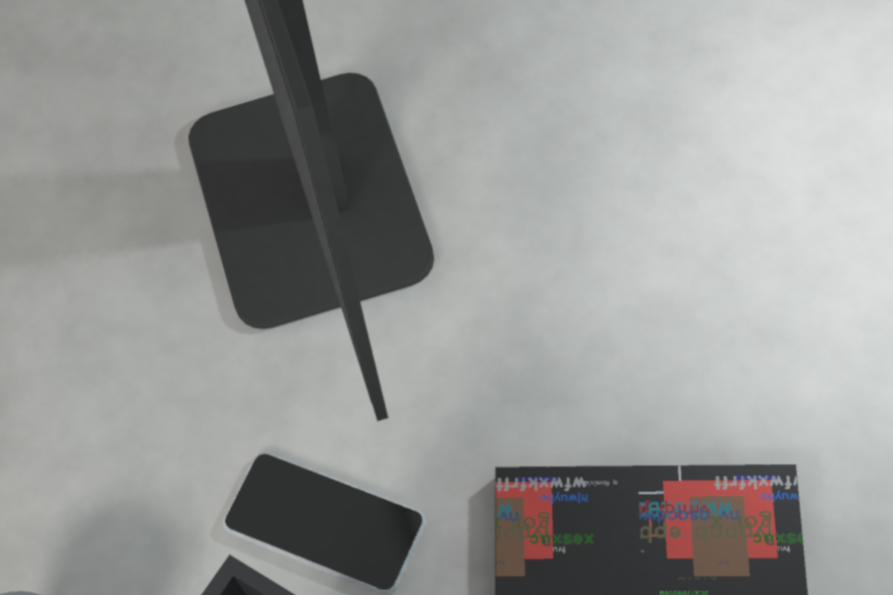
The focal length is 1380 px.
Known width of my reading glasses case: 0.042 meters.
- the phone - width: 0.071 meters
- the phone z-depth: 1.046 meters
